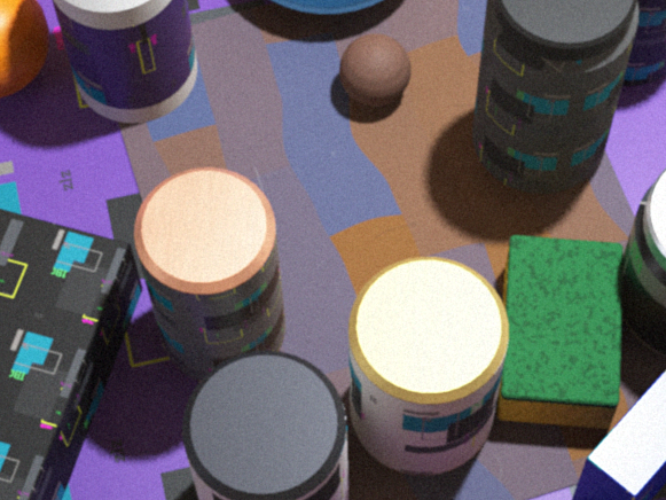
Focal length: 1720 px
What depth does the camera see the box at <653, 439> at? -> 803 millimetres
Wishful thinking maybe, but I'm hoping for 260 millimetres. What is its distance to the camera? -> 803 millimetres
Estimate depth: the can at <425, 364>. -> 782 millimetres
